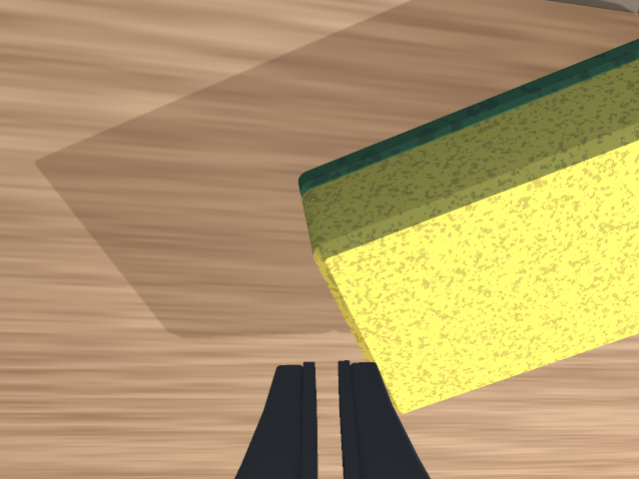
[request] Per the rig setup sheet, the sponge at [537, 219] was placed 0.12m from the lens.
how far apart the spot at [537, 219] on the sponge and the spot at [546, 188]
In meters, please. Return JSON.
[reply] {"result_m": 0.007}
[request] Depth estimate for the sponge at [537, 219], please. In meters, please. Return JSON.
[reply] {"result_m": 0.12}
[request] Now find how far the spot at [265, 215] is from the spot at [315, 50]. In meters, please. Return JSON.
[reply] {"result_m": 0.04}
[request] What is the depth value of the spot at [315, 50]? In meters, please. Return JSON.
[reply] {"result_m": 0.124}
